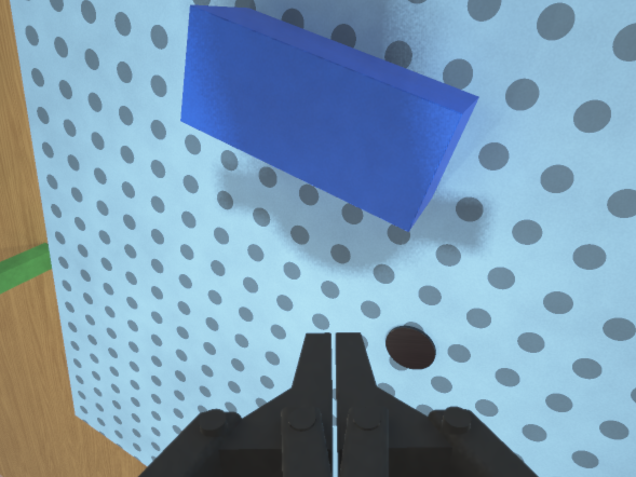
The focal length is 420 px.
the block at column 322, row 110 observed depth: 14 centimeters
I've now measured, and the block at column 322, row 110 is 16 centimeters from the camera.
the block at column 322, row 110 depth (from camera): 16 centimeters
